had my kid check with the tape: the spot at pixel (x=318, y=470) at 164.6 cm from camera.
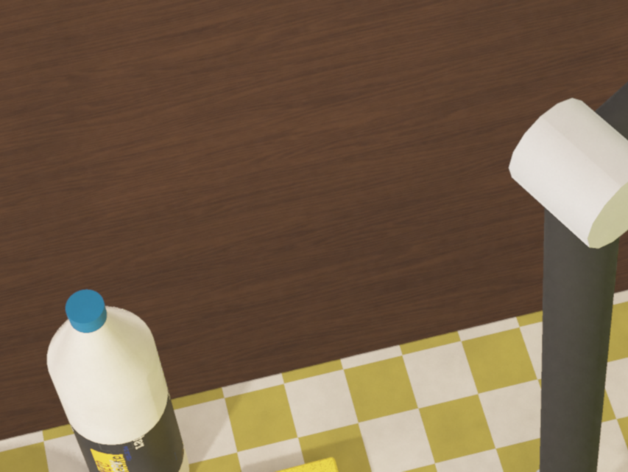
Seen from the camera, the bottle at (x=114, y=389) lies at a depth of 145.6 cm.
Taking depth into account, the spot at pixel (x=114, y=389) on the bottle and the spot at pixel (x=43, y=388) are 103.1 cm apart.
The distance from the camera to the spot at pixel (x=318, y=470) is 164.6 cm.
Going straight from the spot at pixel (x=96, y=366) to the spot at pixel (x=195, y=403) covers 29.9 cm.
